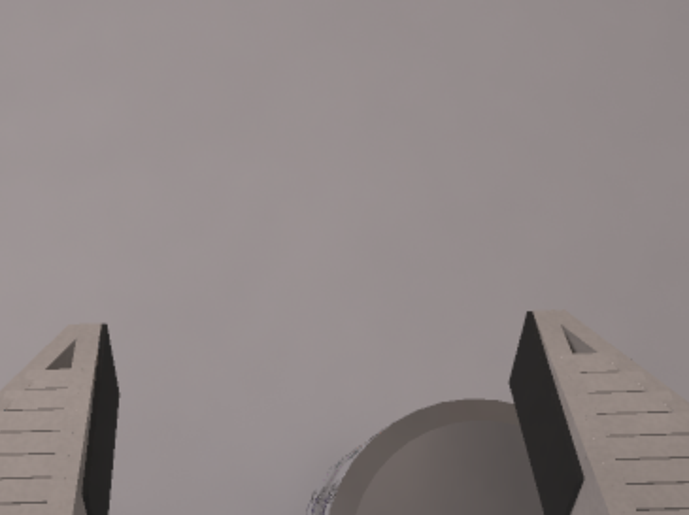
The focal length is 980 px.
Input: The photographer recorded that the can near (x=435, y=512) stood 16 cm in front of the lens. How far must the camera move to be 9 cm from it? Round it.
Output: 7 cm
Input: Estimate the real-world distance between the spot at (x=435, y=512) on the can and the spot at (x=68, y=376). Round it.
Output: 6 cm
